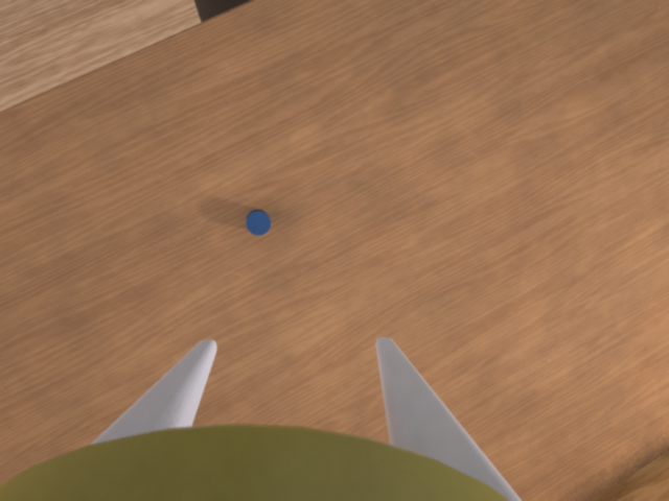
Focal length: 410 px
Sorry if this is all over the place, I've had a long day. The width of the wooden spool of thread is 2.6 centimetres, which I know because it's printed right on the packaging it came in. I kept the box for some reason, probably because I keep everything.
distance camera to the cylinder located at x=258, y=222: 34.8 centimetres
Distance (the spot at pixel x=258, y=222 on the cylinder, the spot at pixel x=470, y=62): 24.8 centimetres
